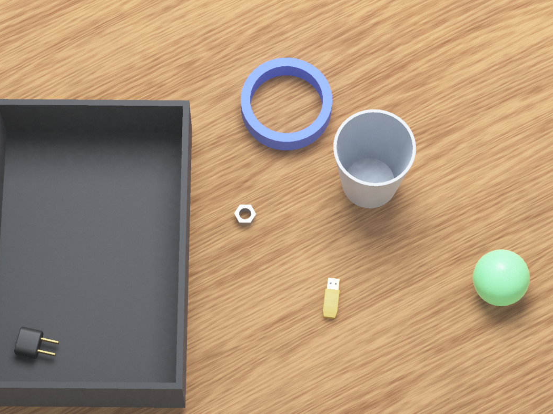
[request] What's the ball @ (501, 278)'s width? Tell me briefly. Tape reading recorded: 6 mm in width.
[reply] It looks closer to 6 cm, so I'd double-check that 6 mm.
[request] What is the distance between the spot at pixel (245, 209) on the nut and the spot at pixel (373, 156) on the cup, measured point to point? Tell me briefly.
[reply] Looks like 14 cm.
